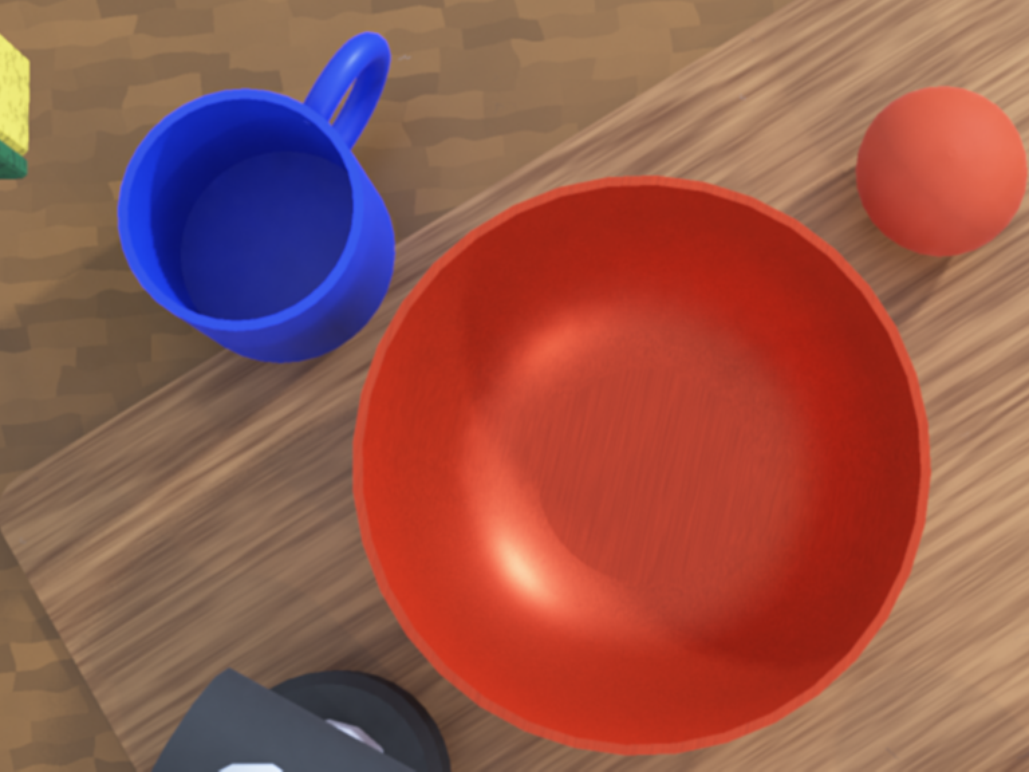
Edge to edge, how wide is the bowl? 0.177 m.
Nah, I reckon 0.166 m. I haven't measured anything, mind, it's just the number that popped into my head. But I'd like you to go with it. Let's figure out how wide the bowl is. 0.177 m.
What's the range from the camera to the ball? 0.694 m.
